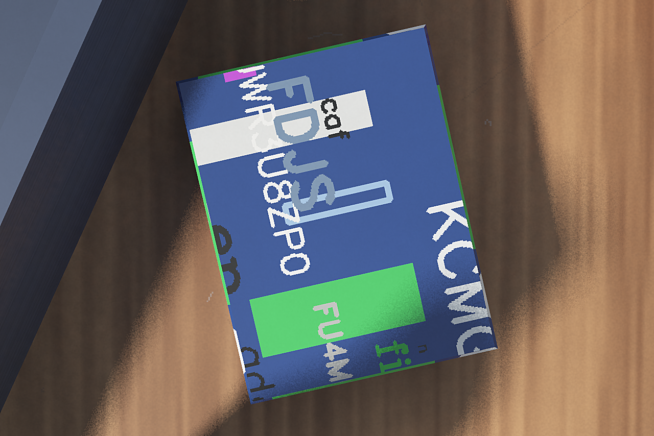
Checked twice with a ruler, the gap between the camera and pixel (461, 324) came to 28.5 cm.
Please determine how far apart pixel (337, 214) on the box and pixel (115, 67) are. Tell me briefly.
Straight line: 8 cm.
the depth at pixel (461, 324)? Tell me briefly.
It's 28.5 cm away.
